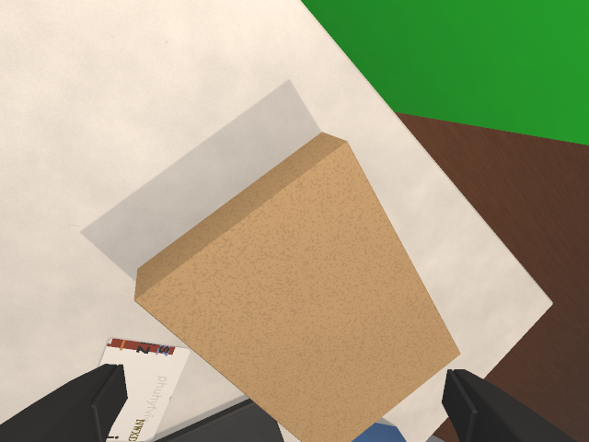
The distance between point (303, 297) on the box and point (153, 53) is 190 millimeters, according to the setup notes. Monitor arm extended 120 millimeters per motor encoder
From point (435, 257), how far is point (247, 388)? around 215 millimeters
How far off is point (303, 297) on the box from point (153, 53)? 190 millimeters
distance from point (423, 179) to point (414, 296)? around 103 millimeters
